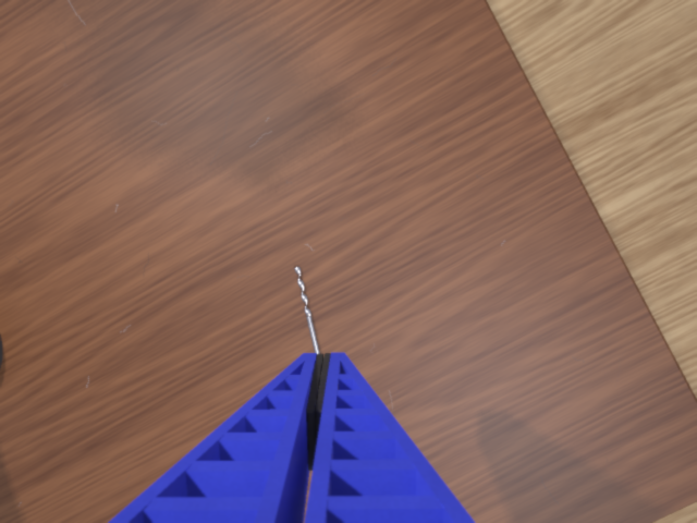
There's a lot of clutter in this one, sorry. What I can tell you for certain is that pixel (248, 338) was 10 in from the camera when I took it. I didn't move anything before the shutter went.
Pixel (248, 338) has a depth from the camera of 10 in.
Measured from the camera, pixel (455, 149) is 9 in away.
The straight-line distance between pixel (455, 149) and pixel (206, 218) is 5 in.
